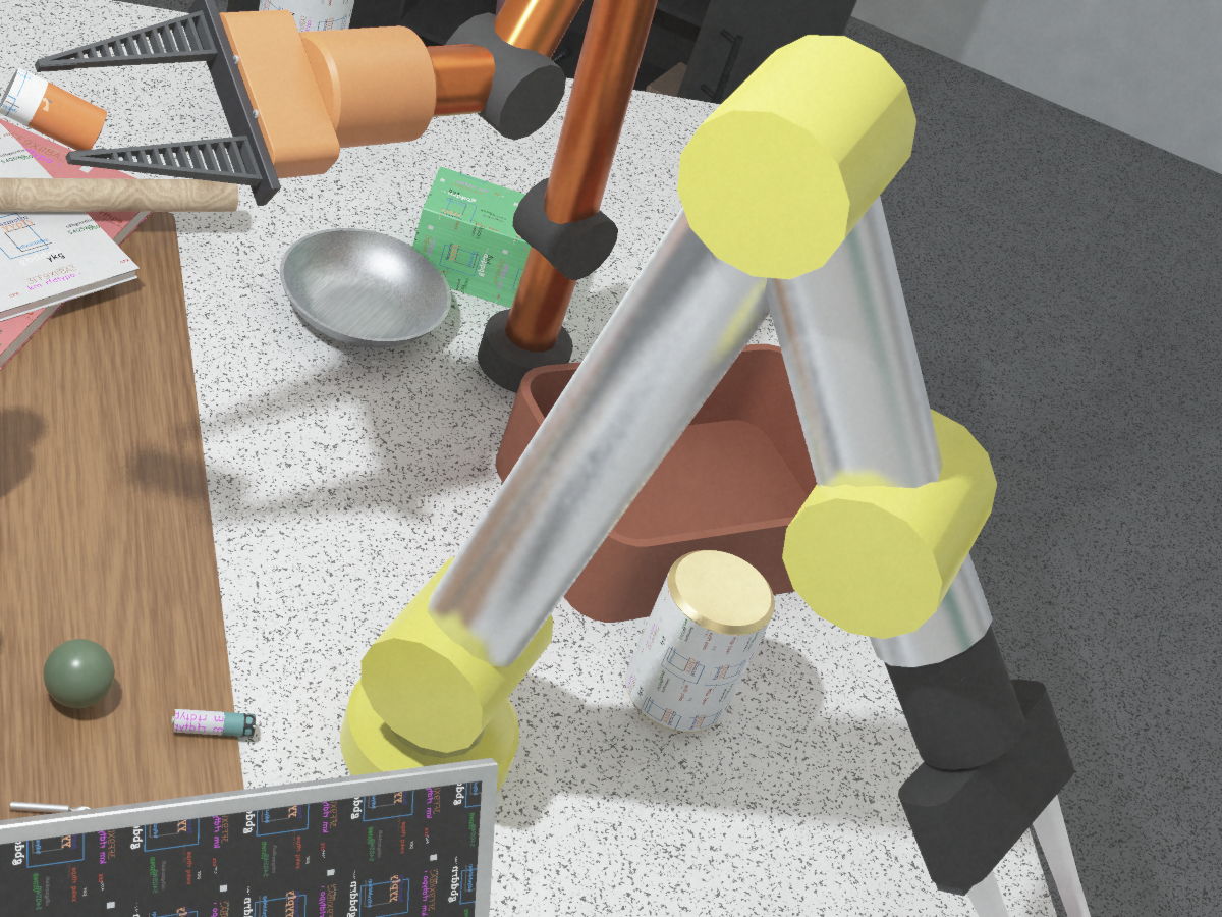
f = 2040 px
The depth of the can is 1328 millimeters.
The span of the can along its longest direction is 126 millimeters.
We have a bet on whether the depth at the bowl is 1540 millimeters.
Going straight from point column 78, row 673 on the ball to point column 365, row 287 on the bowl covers 492 millimeters.
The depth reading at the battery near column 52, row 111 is 1066 millimeters.
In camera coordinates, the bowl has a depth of 1633 millimeters.
